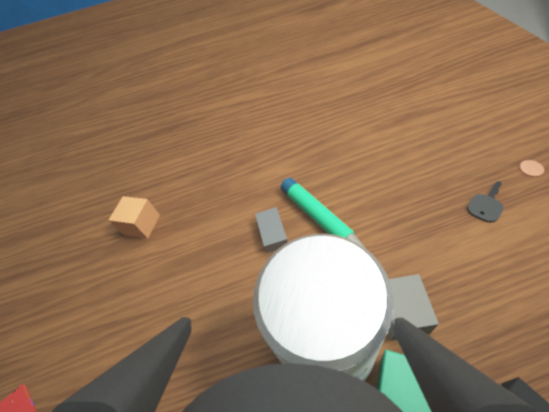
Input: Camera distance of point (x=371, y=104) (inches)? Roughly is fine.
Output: 16
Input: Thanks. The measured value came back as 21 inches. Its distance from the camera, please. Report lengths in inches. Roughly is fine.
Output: 21
